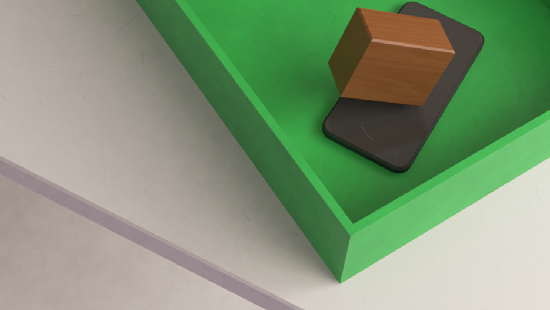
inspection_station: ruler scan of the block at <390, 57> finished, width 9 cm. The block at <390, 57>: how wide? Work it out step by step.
Real size = 9.0 cm, as given
No estimate is needed, so the answer is 9.0 cm.
